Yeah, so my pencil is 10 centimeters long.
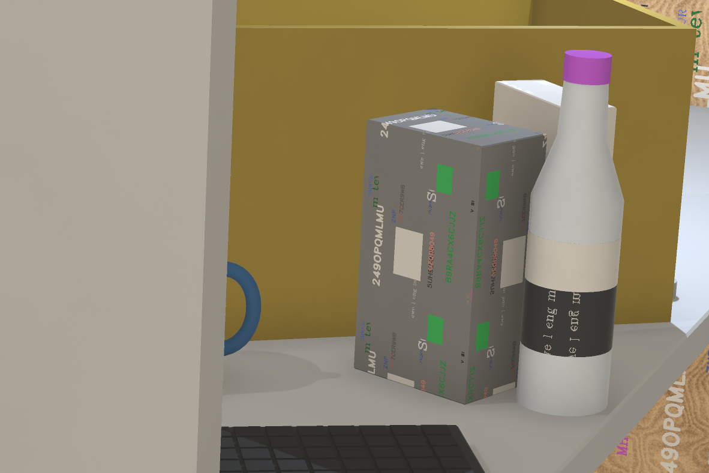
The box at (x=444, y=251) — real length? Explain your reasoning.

Depth: about 147.6 cm
Edge pixels: (424, 390), (459, 114)
Size in the image = sqrt((459 - 424)^2 + (390 - 114)^2) = 278 px
Focal length: about 2240 px
Physical size = depth * size in the image / focal length = 147.6 * 278 / 2240 = 18.3 cm
